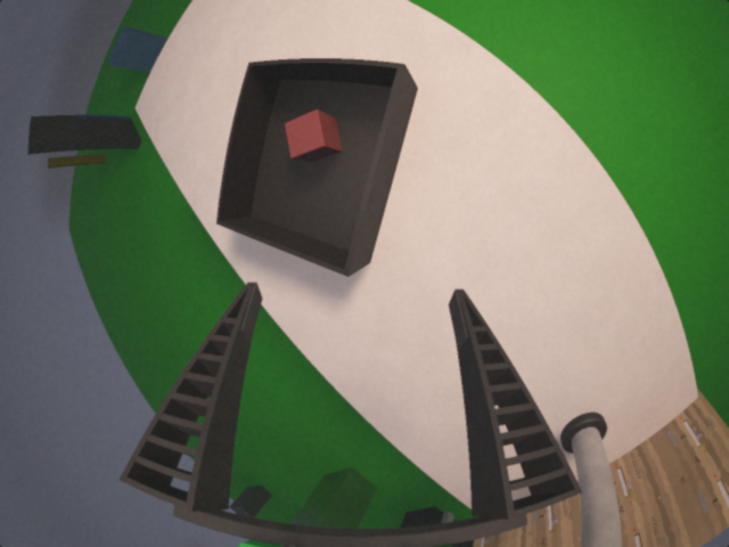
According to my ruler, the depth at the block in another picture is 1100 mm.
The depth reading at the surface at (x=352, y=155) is 376 mm.
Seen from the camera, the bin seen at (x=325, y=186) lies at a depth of 403 mm.
